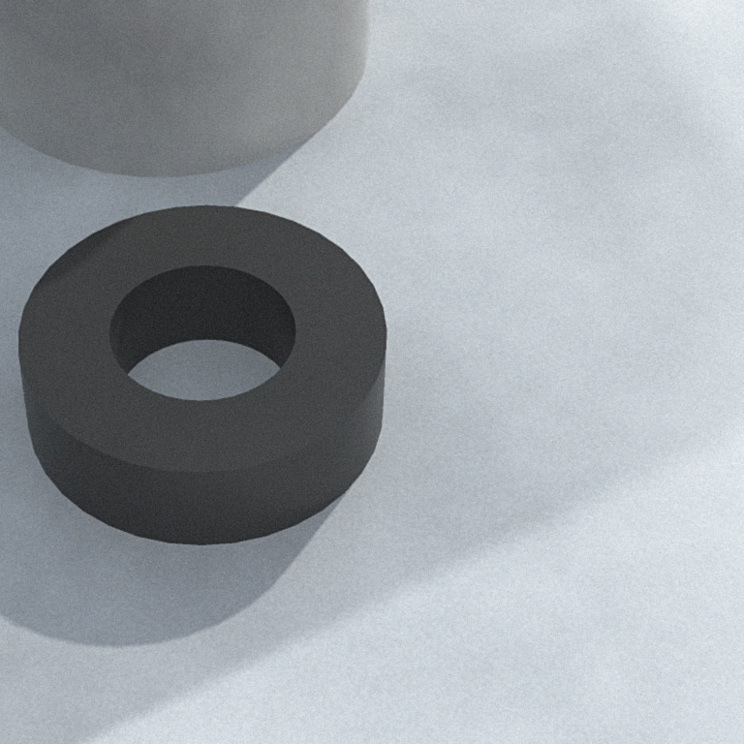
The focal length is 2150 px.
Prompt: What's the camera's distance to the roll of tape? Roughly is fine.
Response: 35 centimetres

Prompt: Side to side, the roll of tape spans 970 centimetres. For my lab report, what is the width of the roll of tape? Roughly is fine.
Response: It looks closer to 6 centimetres, so I'd double-check that 970 centimetres.

